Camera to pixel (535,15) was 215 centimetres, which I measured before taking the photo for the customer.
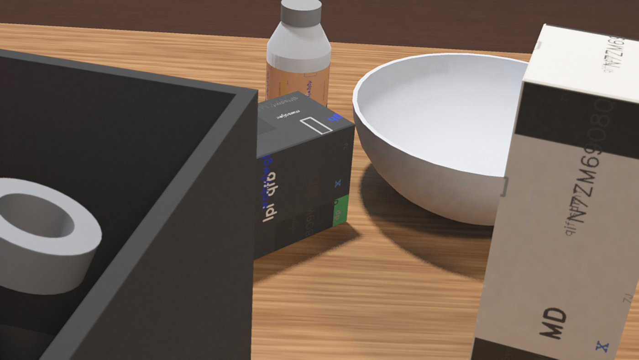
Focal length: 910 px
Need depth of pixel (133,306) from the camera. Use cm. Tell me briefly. 23.1 centimetres from the camera.
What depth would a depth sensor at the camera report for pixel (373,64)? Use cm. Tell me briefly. The camera is 66.7 centimetres from pixel (373,64).
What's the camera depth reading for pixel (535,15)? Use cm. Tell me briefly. 215 centimetres.
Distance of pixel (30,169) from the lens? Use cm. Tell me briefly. Depth: 35.1 centimetres.
